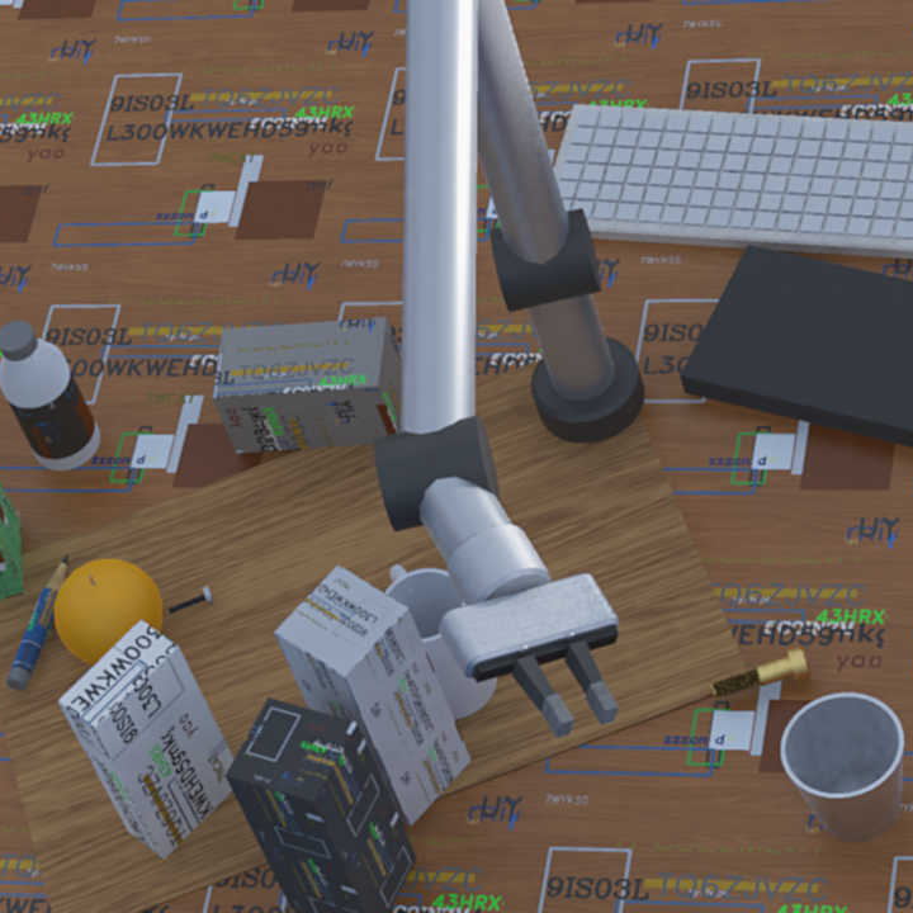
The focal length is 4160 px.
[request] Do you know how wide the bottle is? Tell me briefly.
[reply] 5 cm, roughly.
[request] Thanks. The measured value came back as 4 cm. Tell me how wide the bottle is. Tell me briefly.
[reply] 4 cm wide.
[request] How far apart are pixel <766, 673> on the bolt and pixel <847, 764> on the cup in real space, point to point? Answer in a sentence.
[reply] It comes to 7 cm.
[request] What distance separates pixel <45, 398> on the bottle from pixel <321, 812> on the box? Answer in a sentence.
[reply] I get 39 cm.
